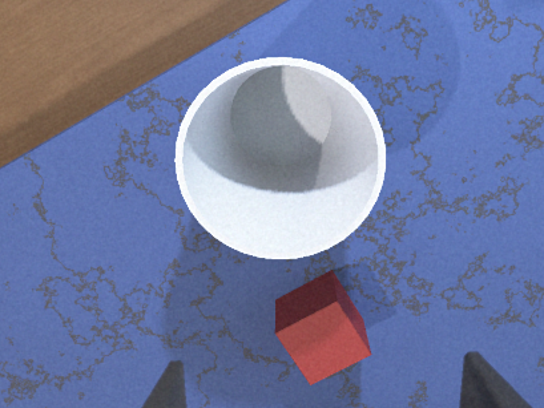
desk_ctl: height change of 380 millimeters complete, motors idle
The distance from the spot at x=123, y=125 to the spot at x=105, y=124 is 10 millimeters.
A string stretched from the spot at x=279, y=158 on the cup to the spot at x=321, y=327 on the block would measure 98 millimeters.
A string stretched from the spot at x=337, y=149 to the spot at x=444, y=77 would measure 76 millimeters.
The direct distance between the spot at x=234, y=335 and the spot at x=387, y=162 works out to 146 millimeters.
